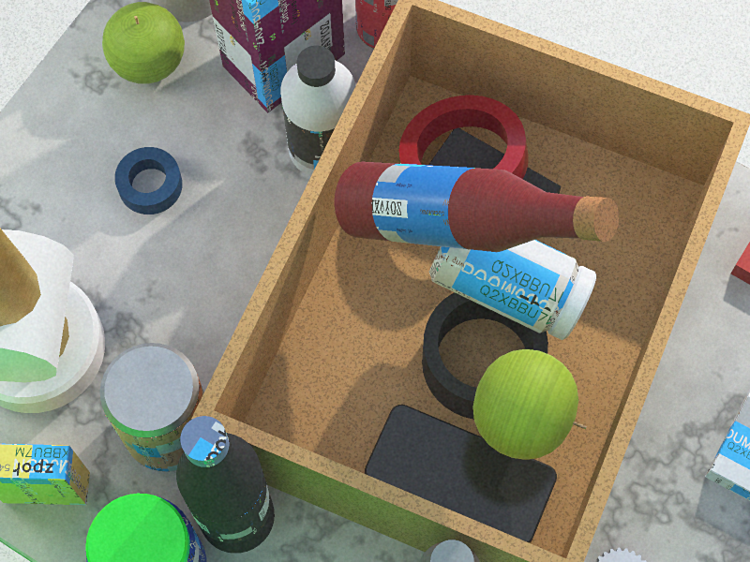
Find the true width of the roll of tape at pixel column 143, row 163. about 5.4cm
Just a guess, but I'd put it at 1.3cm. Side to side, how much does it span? about 5.4cm
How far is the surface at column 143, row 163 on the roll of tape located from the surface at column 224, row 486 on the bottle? about 37.2cm
